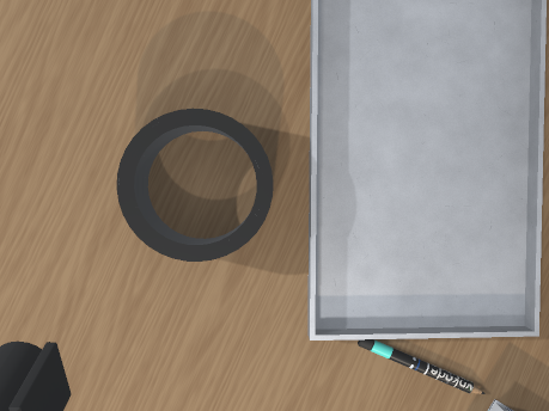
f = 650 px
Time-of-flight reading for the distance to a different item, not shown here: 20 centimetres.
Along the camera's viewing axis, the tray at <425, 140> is 46.4 centimetres out.
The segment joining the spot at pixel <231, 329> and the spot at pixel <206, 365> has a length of 3.1 centimetres.
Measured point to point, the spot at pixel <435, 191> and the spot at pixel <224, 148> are 15.6 centimetres apart.
